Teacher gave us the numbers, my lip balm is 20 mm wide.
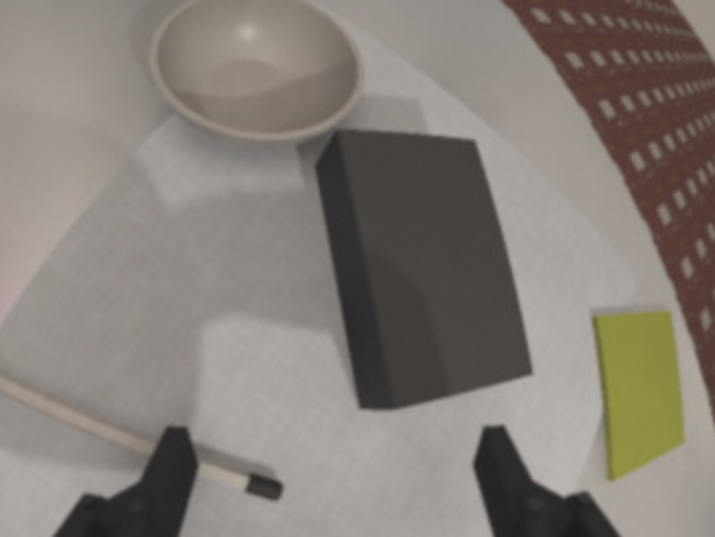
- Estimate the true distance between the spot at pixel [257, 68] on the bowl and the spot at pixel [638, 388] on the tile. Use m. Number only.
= 0.283
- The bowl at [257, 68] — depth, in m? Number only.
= 0.197
